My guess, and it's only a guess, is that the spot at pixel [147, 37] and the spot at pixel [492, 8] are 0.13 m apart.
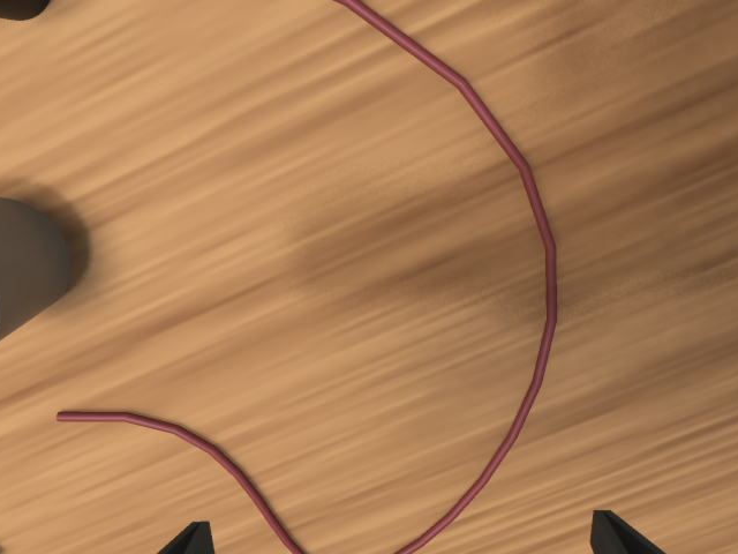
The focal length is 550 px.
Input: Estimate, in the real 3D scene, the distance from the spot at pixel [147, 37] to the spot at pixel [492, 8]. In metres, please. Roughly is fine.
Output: 0.1 m
